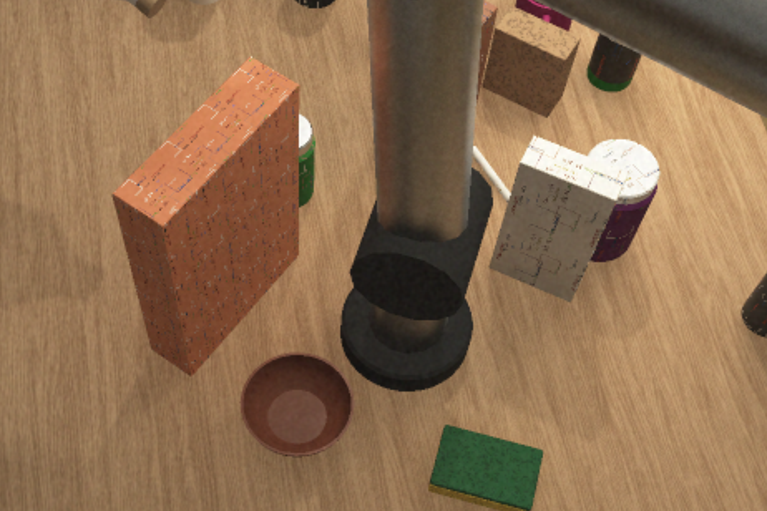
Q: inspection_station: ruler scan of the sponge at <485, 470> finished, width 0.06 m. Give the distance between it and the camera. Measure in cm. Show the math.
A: Physical size ≈ 6.0 cm, as given
Edge pixels: (478, 503), (495, 439)
Apparent size = √((495 − 478)² + (503 − 439)²) = 66 px
Focal length ≈ 1090 px
Distance from the camera = focal length × physical size ÷ apparent size = 1090 × 6.0 ÷ 66 = 99.1 cm
